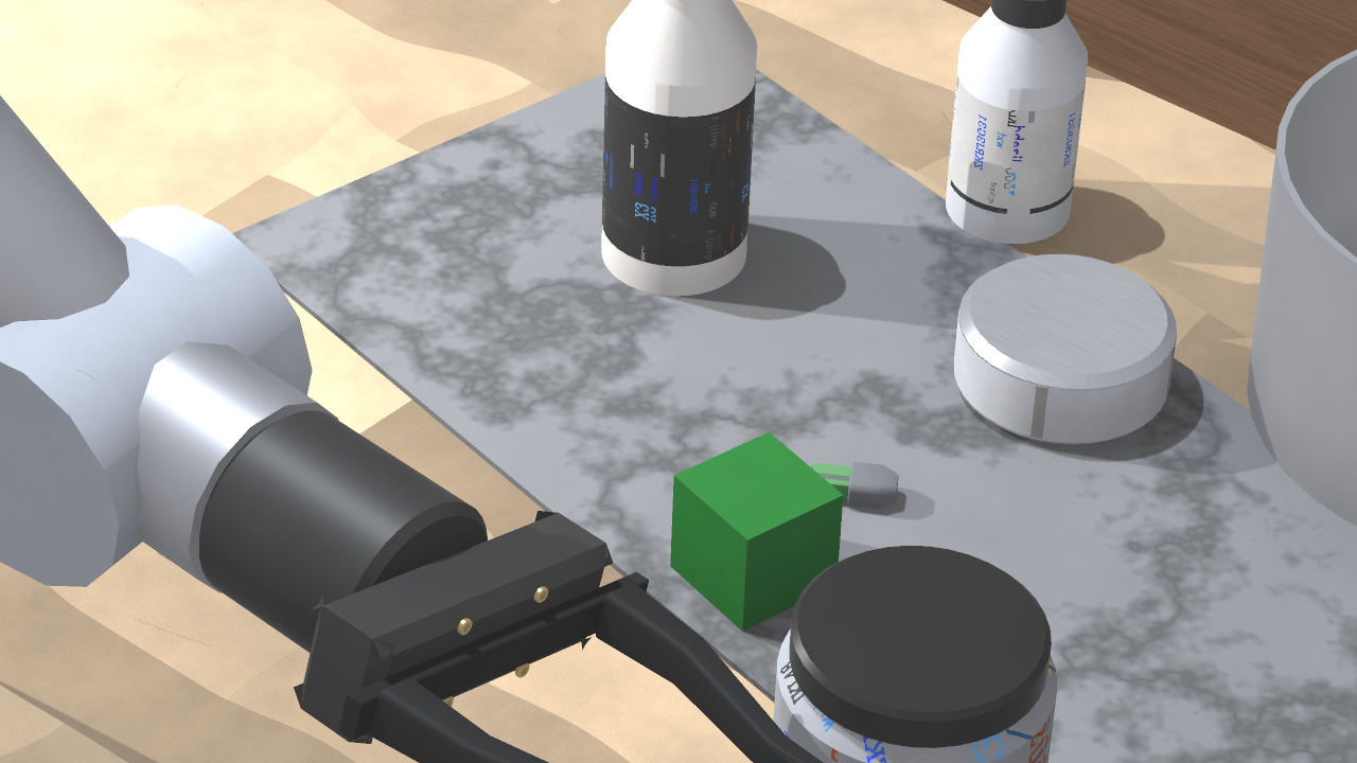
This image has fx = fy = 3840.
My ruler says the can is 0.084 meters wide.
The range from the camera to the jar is 1.185 meters.
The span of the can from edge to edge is 0.084 meters.
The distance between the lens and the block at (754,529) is 1.38 meters.
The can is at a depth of 1.483 meters.
